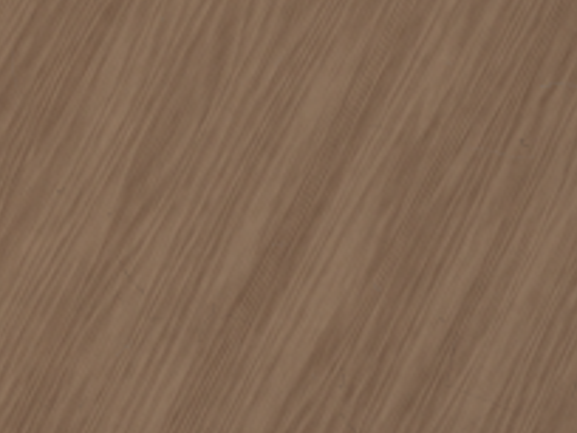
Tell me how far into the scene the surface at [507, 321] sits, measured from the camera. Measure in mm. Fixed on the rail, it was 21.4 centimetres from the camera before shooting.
The depth of the surface at [507, 321] is 214 millimeters.

